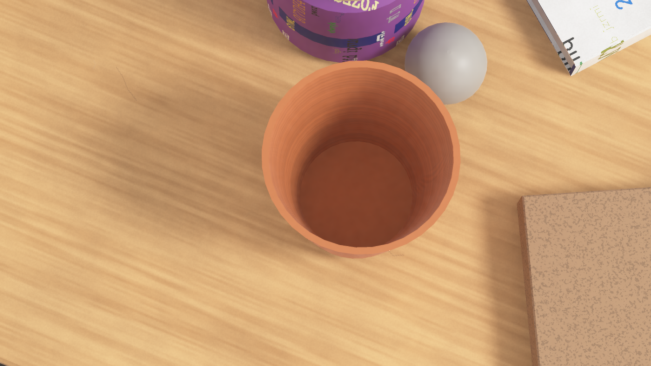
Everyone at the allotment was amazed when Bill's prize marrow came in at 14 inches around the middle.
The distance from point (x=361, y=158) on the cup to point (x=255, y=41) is 3 inches.
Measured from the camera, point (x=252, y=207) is 31 inches away.
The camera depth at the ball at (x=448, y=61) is 30 inches.
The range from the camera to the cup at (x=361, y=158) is 31 inches.
